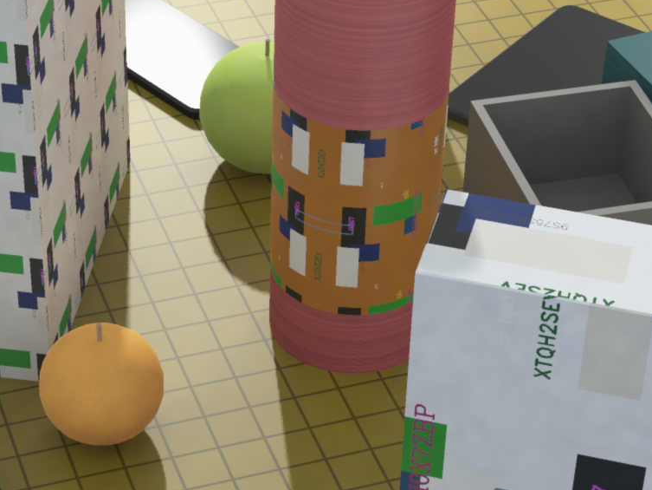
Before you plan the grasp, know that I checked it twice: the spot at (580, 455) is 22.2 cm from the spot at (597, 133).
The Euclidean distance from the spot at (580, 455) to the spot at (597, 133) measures 22.2 cm.
